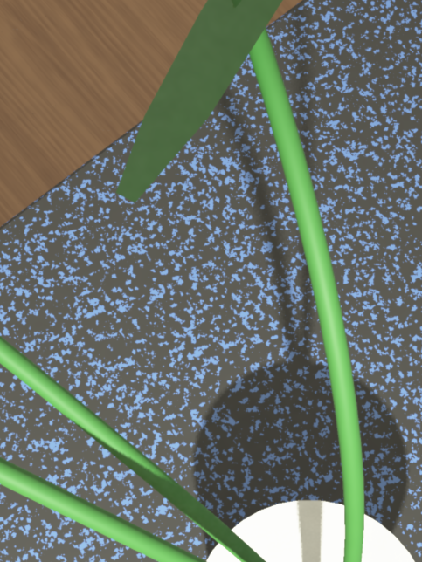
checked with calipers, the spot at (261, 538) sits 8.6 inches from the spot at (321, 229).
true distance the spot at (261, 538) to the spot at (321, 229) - 8.6 inches
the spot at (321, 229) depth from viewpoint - 7 inches
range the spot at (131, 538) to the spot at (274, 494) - 10.7 inches
